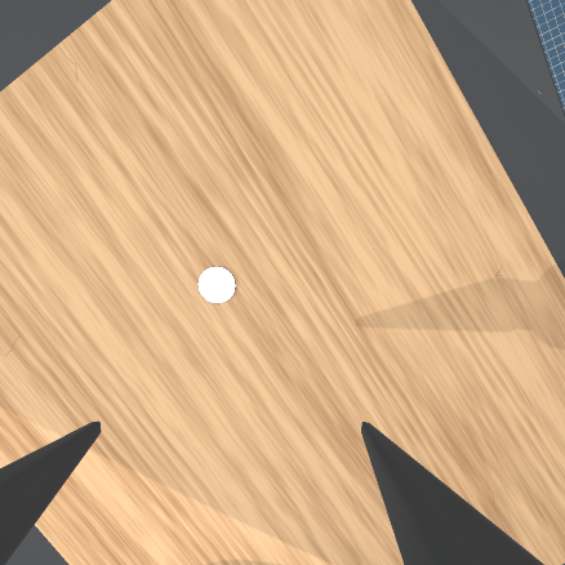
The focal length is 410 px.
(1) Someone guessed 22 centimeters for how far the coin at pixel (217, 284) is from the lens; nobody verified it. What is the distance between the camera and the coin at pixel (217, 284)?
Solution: 22.3 centimeters
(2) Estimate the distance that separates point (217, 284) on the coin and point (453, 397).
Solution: 14.7 centimeters
